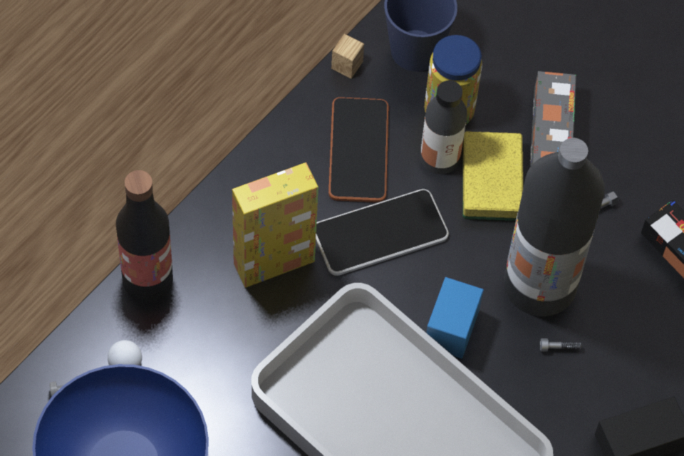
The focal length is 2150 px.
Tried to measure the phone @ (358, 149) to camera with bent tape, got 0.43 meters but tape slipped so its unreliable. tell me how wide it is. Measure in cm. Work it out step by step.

Depth ≈ 263.7 cm
Opposite edges: (331, 148), (387, 150)
Size in the image = sqrt((387 - 331)^2 + (150 - 148)^2) = 56 px
Real size = depth * size in the image / focal length = 263.7 * 56 / 2150 = 6.9 cm
